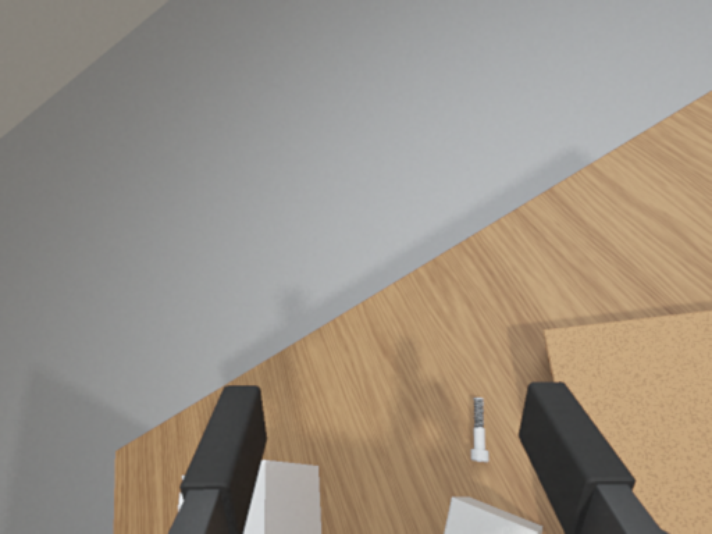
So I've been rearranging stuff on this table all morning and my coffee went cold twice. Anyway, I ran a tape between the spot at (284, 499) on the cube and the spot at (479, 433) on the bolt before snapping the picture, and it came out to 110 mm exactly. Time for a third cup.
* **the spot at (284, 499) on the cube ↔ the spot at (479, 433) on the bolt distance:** 110 mm
